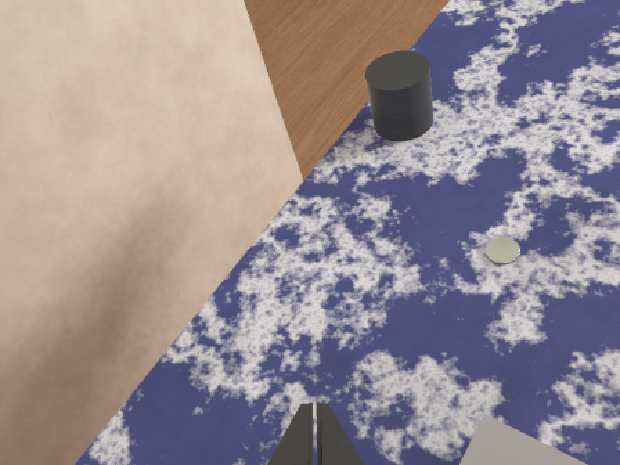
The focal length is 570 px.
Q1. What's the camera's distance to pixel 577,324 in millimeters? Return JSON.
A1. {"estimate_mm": 290}

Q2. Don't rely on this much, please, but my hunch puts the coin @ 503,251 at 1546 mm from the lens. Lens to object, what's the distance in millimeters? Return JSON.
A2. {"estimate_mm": 326}

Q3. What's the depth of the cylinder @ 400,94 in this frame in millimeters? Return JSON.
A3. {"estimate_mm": 375}

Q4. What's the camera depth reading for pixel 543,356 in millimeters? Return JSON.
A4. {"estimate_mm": 284}

